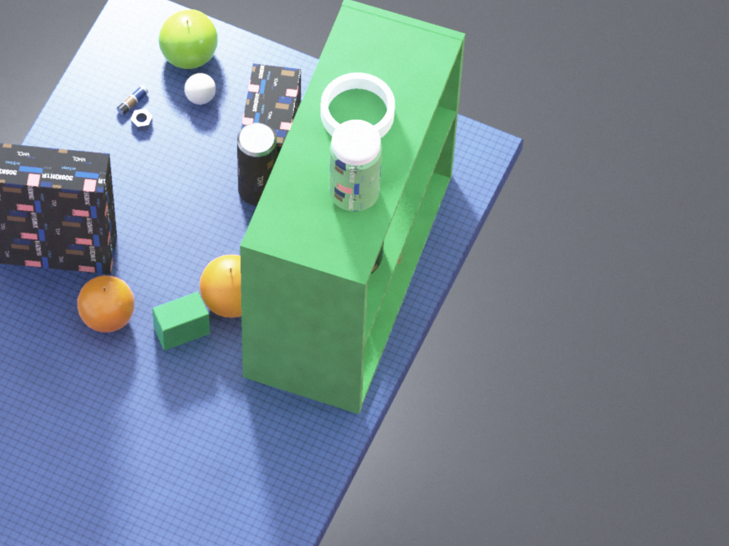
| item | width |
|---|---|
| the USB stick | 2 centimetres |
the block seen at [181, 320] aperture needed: 7 centimetres.
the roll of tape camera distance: 391 centimetres.
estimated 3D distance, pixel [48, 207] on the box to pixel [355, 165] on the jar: 50 centimetres.
